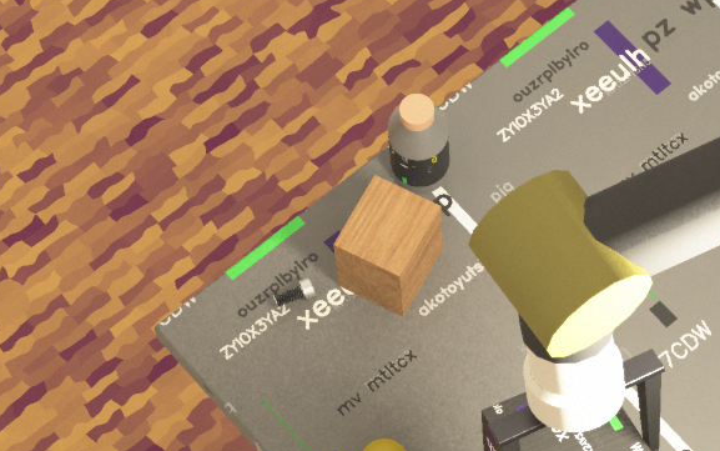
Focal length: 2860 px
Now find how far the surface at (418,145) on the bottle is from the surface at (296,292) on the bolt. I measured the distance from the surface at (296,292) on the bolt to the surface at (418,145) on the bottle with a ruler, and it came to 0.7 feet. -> 0.7 feet
